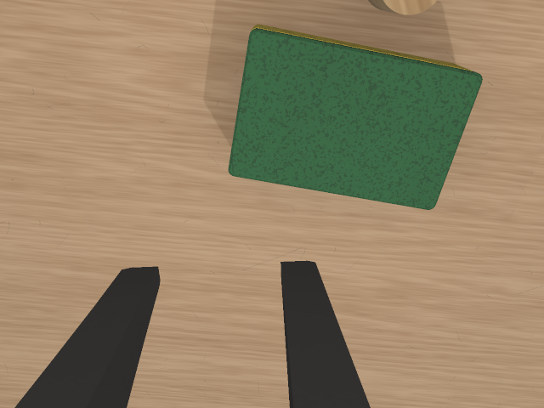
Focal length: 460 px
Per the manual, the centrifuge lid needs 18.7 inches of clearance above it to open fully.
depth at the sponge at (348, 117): 7.5 inches.
